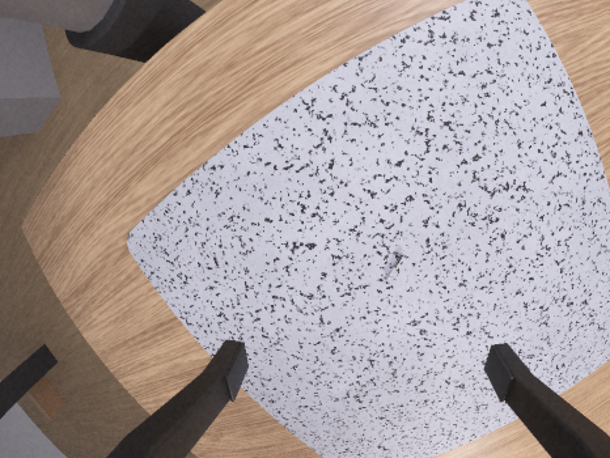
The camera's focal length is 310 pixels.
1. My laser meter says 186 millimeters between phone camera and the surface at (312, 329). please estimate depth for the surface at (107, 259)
204 millimeters
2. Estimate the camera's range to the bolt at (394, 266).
162 millimeters
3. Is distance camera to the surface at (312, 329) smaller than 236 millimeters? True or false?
True
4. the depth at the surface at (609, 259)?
137 millimeters
